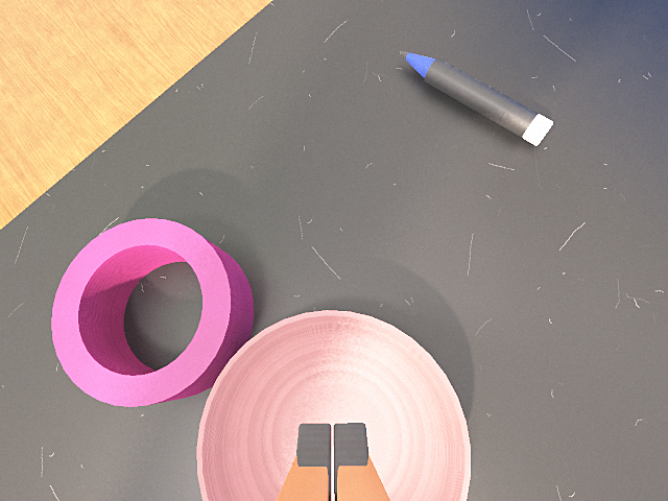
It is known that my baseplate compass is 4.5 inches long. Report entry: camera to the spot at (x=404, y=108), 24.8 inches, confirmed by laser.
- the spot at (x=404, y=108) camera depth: 24.8 inches
